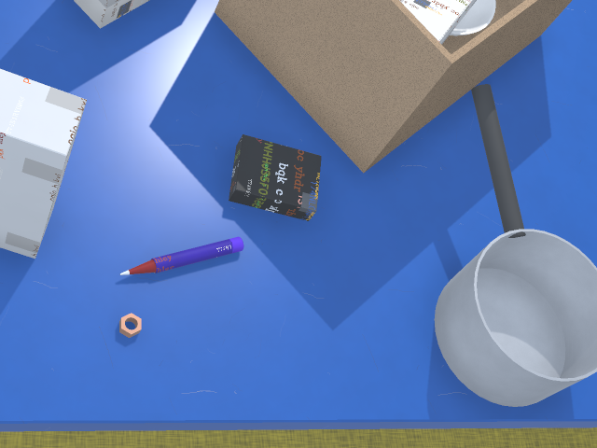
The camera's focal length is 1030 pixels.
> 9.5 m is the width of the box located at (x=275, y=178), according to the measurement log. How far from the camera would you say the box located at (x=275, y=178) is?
110.7cm
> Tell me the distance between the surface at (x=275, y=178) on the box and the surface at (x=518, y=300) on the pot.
31.3cm
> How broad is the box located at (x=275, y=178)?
That 9.5 m doesn't fit this picture. I'd estimate 9.5cm.
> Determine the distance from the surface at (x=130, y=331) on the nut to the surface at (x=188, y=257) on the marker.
10.1cm
